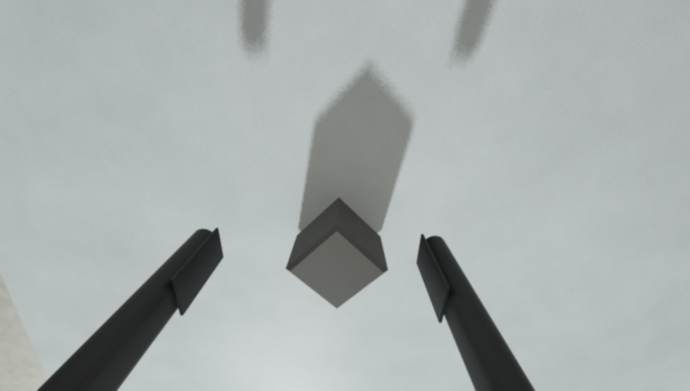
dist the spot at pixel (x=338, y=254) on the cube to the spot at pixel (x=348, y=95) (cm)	6.1
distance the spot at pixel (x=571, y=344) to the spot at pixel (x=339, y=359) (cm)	13.4
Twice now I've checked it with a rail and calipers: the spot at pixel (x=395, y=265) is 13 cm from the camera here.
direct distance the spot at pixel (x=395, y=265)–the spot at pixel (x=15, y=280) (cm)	19.1
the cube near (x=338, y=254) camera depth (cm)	9.5
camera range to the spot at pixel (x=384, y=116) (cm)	10.4
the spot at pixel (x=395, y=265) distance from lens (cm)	13
